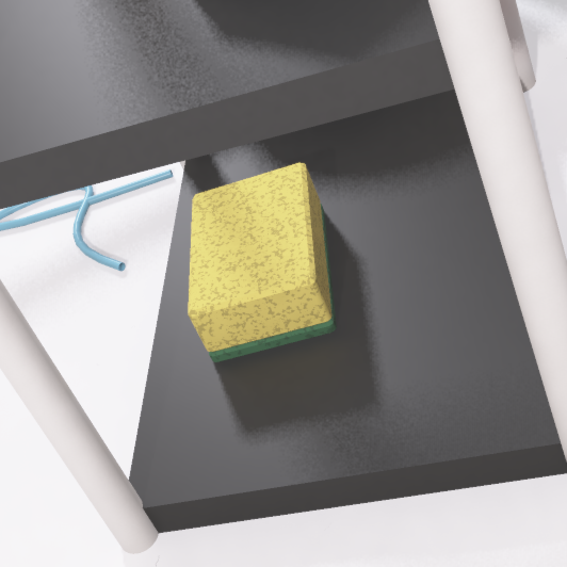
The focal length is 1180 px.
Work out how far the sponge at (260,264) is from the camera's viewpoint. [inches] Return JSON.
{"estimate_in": 21}

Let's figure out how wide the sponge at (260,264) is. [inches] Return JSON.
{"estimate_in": 2.7}

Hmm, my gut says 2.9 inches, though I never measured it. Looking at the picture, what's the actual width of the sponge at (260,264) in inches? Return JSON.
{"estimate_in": 2.7}

